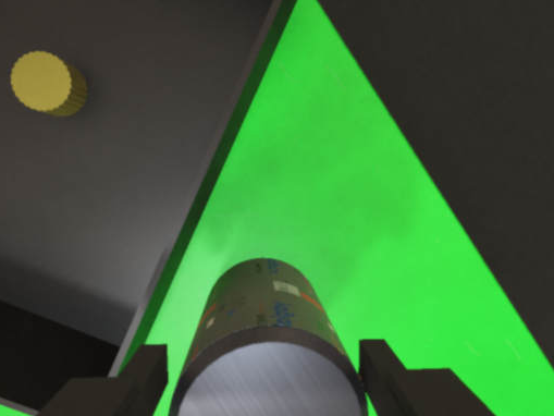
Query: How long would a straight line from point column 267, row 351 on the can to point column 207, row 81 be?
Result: 6.4 inches
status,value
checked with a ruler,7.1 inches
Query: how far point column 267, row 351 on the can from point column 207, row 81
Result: 7.1 inches
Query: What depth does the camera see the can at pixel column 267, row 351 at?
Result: 5.3 inches
